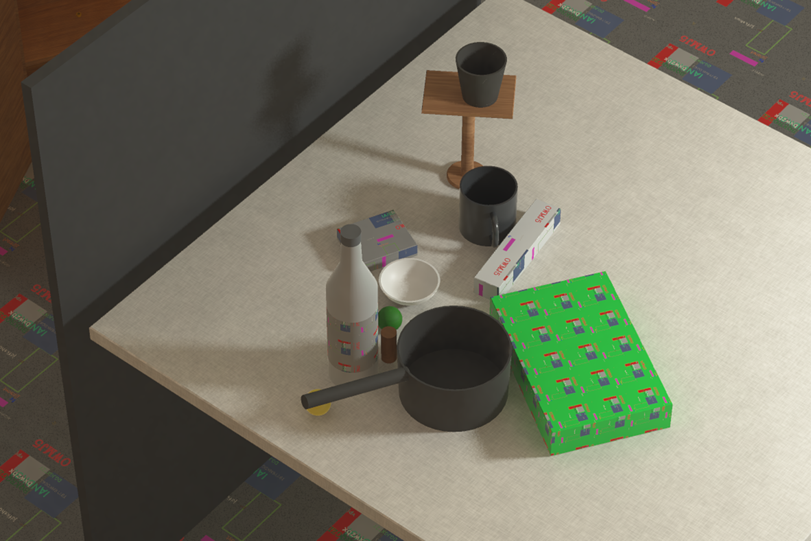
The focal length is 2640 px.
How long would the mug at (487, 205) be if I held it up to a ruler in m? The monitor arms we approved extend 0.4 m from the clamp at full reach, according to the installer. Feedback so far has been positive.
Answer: 0.13 m.
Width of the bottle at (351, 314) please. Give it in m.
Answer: 0.07 m.
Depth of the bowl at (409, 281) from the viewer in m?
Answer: 4.1 m.
